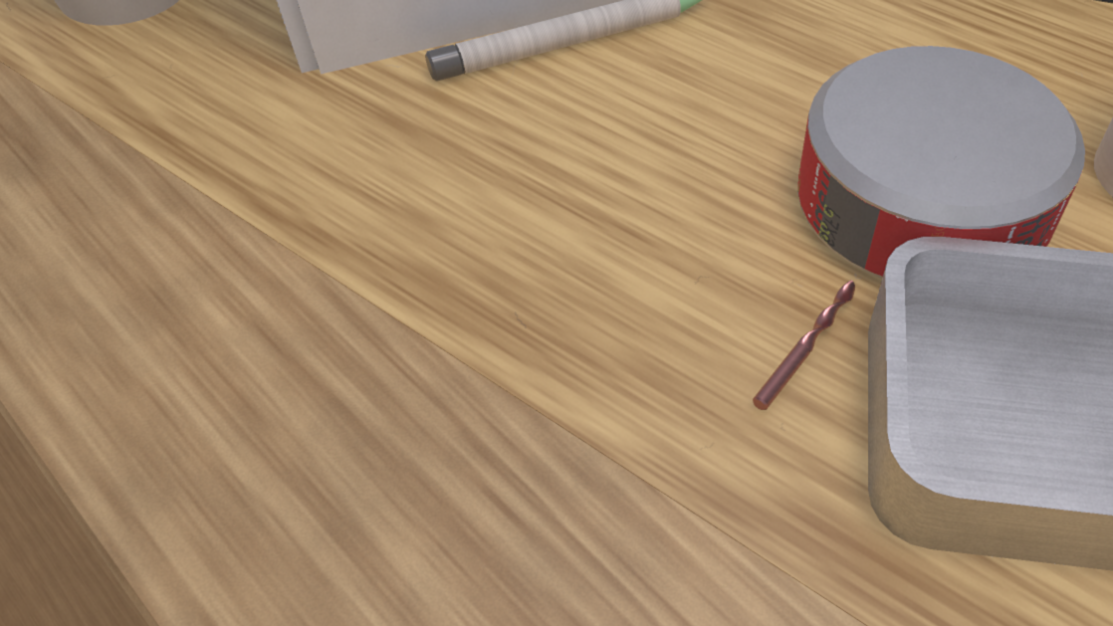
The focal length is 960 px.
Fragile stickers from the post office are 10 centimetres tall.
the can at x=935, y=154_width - 9 centimetres.
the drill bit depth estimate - 28 centimetres.
